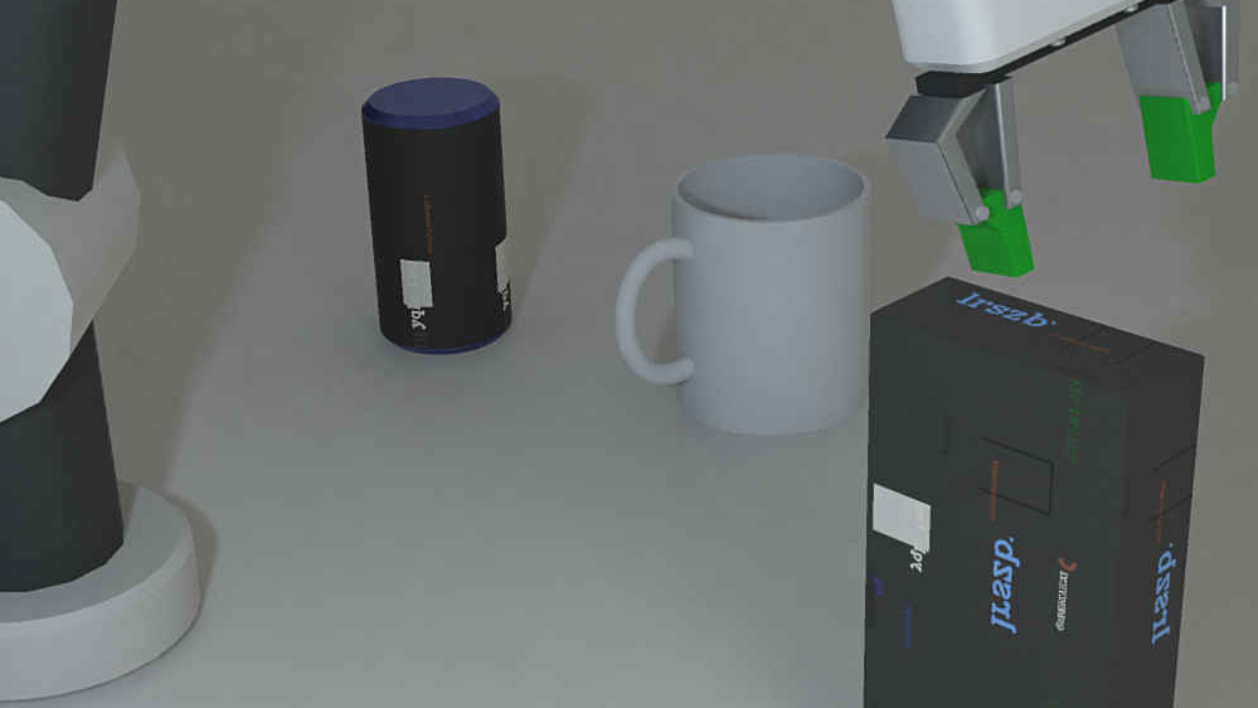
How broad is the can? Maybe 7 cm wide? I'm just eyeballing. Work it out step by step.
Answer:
Depth ≈ 110.5 cm
Edges: (371, 220), (505, 211)
Size in the image = √((505 − 371)² + (220 − 211)²) = 134 px
Focal length ≈ 2300 px
Real size = depth × size in the image / focal length = 110.5 × 134 / 2300 = 6.4 cm
